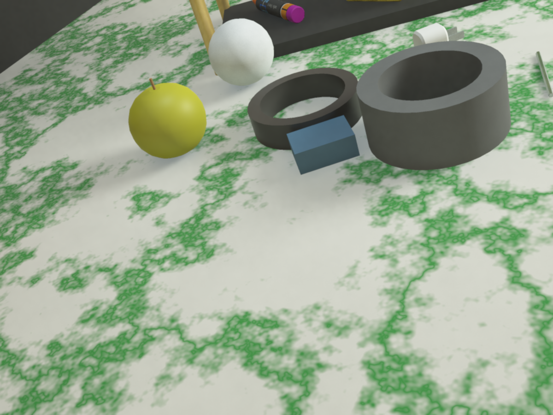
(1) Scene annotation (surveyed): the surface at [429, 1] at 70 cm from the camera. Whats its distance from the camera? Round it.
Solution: The depth is 70 cm.
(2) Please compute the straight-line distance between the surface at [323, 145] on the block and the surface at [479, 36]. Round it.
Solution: Straight line: 23 cm.
